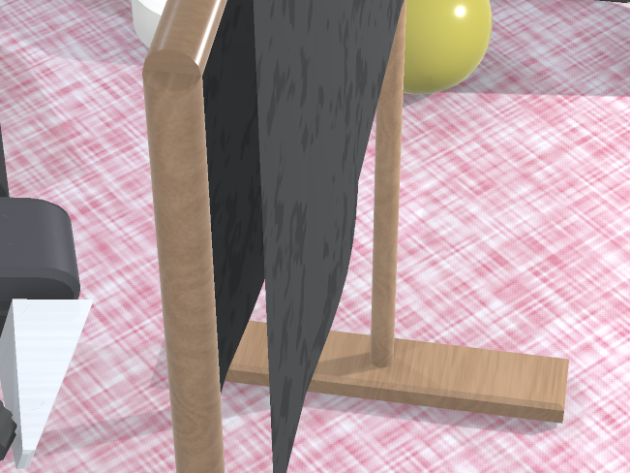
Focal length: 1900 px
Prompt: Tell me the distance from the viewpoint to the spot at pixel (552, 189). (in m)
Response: 0.92 metres

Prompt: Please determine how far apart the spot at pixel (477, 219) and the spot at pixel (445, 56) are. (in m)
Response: 0.085 metres

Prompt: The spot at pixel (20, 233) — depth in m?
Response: 0.694 metres

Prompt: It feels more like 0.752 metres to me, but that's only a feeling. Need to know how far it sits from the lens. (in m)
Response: 0.694 metres

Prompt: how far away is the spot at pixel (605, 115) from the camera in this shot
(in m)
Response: 0.959 metres

